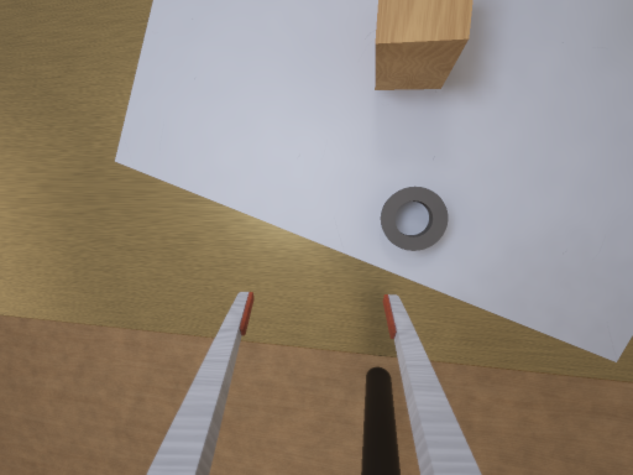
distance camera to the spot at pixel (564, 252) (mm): 251
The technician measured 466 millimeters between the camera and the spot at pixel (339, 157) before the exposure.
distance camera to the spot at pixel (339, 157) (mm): 466
